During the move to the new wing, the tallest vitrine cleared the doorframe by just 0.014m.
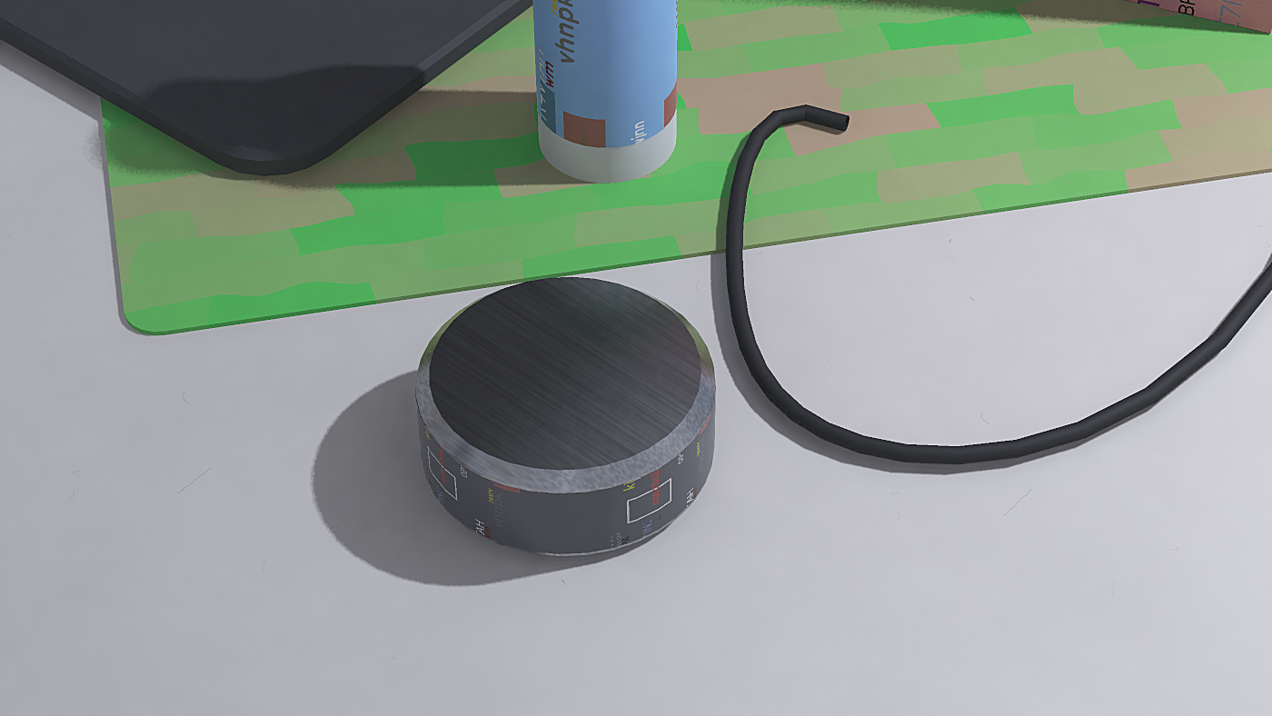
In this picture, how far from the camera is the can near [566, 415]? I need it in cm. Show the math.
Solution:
Actual size ≈ 8.3 cm
Opposite edges: (418, 416), (714, 416)
Size in pixels = 714 - 418 = 296 px
Focal length ≈ 2760 px
Distance from the camera = focal length * actual size / size in pixels = 2760 * 8.3 / 296 = 77.4 cm
